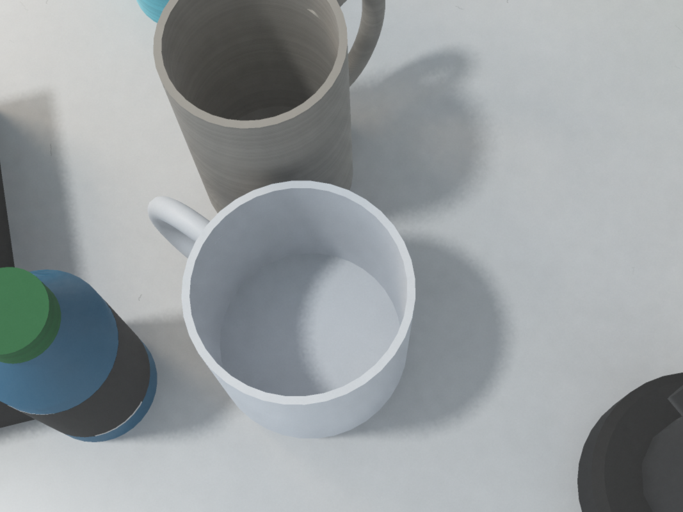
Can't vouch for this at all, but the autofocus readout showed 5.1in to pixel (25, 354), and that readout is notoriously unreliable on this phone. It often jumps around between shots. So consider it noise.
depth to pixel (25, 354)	12.5in
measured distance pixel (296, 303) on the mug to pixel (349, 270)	1.1in
